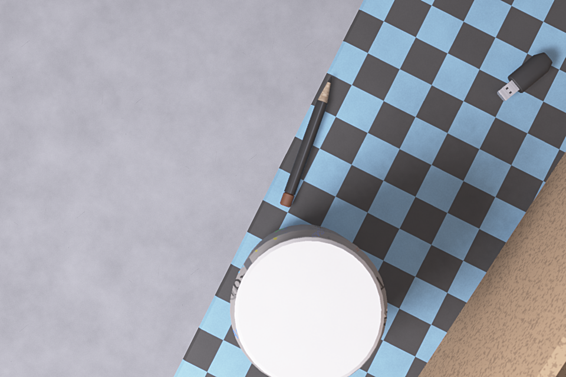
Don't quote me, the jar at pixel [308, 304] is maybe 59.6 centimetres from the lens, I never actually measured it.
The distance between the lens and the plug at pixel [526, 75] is 67.8 centimetres.
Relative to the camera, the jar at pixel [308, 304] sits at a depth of 55.6 centimetres.
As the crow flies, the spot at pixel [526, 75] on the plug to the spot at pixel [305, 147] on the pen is 15.4 centimetres.
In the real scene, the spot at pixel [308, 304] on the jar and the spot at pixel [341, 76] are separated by 19.5 centimetres, point to point.
